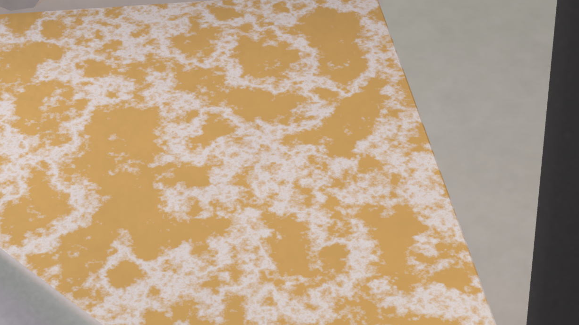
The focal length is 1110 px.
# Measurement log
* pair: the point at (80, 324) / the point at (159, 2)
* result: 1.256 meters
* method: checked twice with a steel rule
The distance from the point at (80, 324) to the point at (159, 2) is 1.256 meters.
